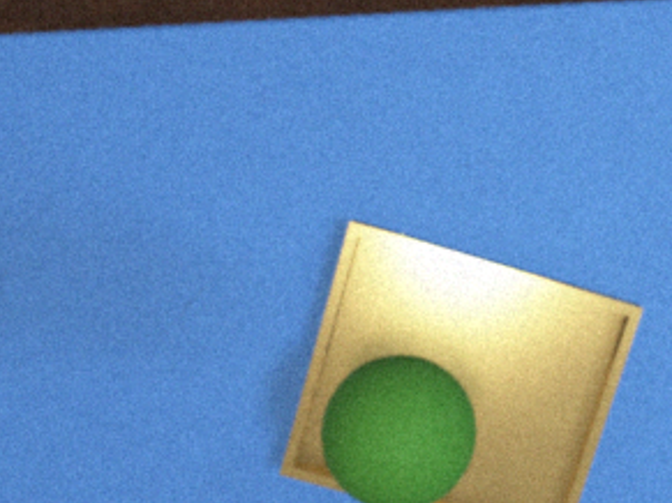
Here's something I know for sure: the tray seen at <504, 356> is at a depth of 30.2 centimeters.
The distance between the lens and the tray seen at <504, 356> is 30.2 centimeters.
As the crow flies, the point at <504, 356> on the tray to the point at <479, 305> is 2.2 centimeters.
